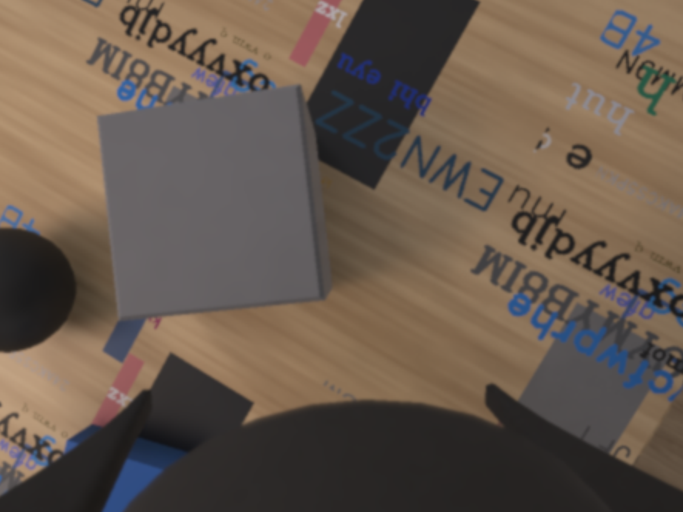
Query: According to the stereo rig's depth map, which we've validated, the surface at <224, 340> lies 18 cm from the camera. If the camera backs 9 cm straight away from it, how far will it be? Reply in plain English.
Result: It works out to 27 cm.
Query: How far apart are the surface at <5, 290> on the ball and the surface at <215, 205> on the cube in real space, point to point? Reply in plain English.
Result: Straight line: 7.4 cm.
